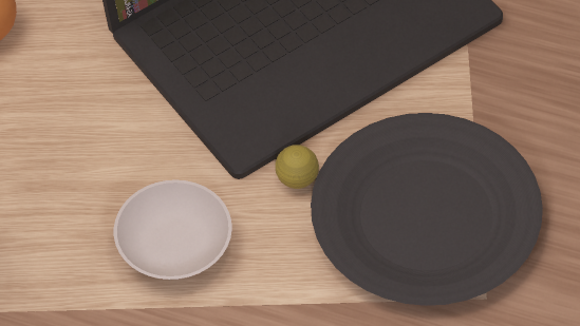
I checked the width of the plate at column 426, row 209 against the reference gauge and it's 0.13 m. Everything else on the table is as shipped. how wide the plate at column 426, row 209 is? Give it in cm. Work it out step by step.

Real size ≈ 13.0 cm (from the question)
Answer: 13.0 cm
